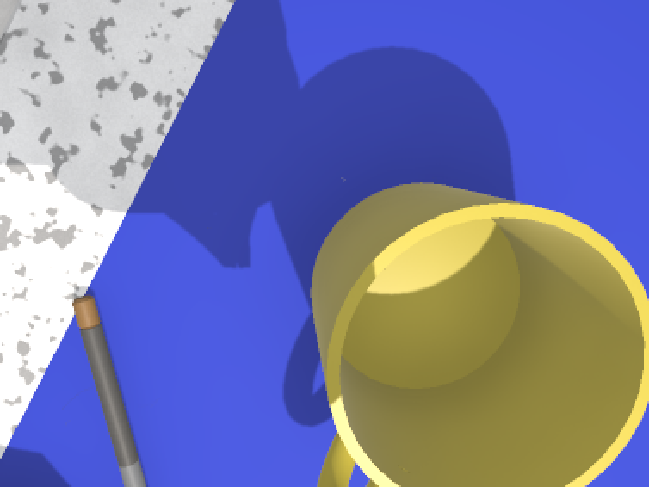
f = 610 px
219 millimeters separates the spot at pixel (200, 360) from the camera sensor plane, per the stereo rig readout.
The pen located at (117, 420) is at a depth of 213 millimeters.
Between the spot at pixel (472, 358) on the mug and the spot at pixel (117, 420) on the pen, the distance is 130 millimeters.
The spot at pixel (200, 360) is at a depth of 219 millimeters.
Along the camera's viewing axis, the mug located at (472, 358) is 221 millimeters out.
